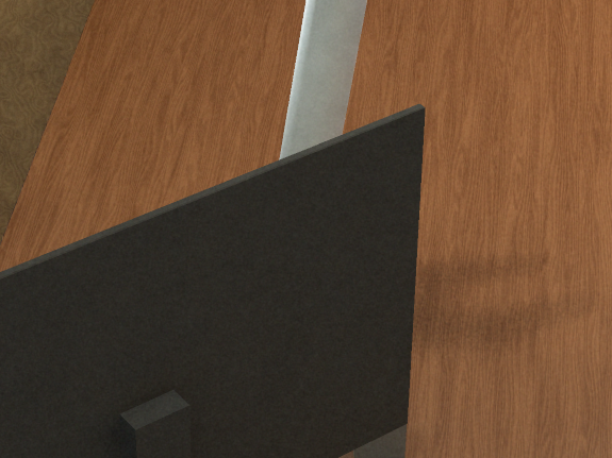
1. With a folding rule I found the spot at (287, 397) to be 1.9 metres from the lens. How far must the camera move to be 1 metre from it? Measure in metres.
0.9 metres.
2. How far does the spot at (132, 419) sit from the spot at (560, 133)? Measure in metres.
1.02 metres.
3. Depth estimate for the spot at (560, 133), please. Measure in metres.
2.63 metres.
